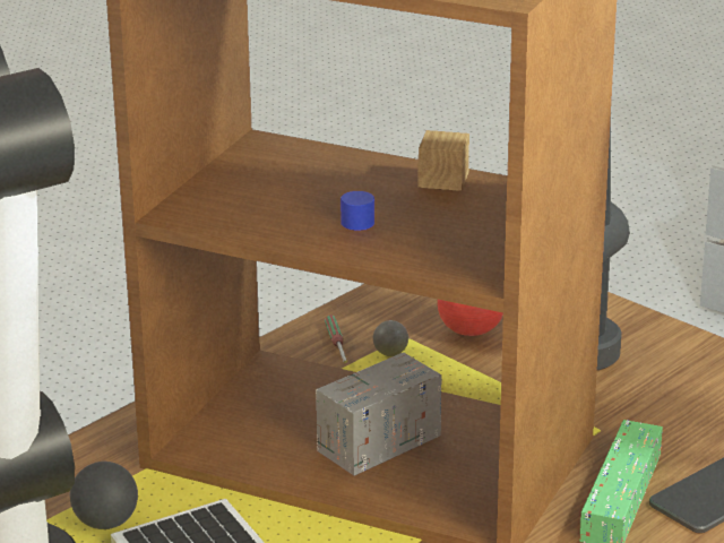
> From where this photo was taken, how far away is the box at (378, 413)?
Roughly 2.11 m.
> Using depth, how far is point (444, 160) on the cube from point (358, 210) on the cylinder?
Roughly 0.13 m.
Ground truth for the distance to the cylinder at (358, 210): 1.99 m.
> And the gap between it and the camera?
1.99 m.
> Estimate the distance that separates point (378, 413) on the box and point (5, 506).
Roughly 0.43 m.
